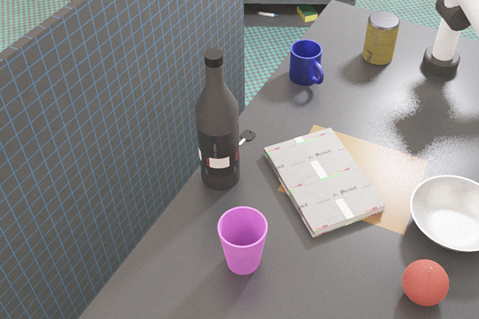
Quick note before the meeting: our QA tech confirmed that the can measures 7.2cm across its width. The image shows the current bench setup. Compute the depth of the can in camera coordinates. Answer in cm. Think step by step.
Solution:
True size ≈ 7.2 cm (given)
Opposite edges: (365, 35), (395, 41)
Size in the image = √((395 - 365)² + (41 - 35)²) = 31 px
Focal length ≈ 580 px
Distance from the camera = focal length × true size / size in the image = 580 × 7.2 / 31 = 134.7 cm
